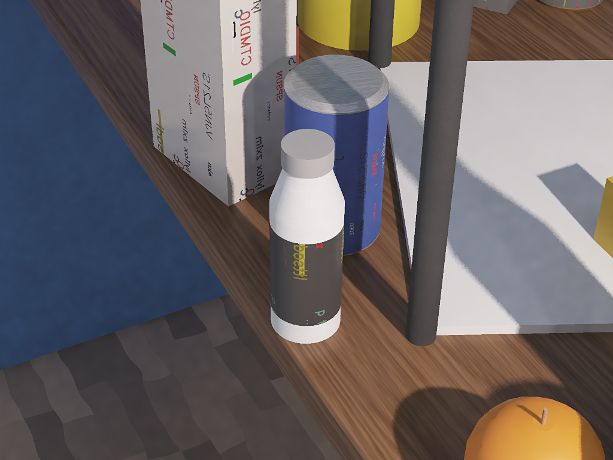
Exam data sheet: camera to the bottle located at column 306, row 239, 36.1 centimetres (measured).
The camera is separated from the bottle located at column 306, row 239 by 36.1 centimetres.
